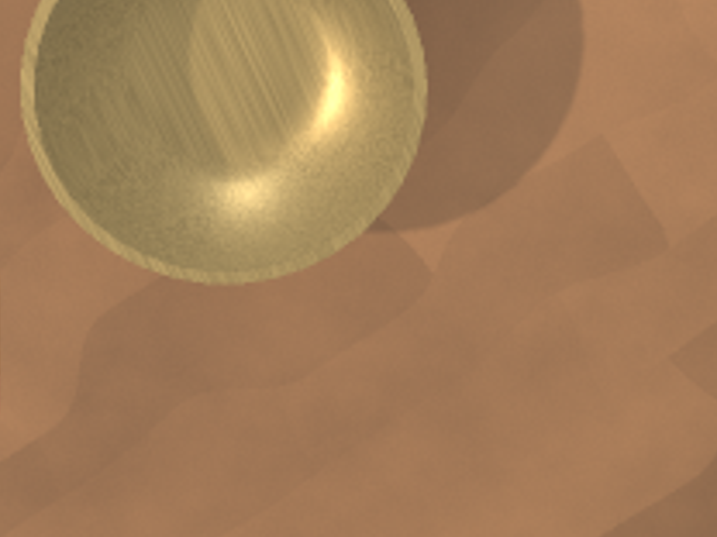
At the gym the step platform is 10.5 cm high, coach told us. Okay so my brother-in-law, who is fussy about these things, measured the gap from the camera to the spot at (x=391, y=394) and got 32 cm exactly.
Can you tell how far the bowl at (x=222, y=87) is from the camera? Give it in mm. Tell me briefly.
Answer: Along the camera's viewing axis, the bowl at (x=222, y=87) is 282mm out.
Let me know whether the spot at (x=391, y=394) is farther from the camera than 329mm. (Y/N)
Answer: N
